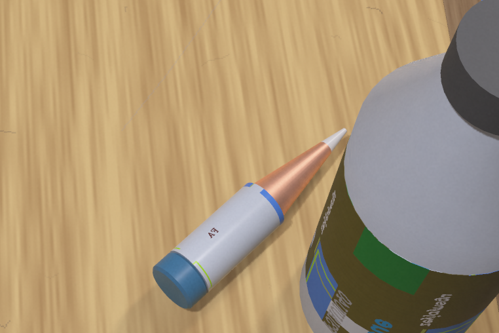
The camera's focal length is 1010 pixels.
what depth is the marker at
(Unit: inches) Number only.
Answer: 13.4
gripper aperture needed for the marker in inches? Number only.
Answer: 0.7
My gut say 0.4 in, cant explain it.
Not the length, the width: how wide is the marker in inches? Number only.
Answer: 0.7
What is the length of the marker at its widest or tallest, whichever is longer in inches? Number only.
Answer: 3.6
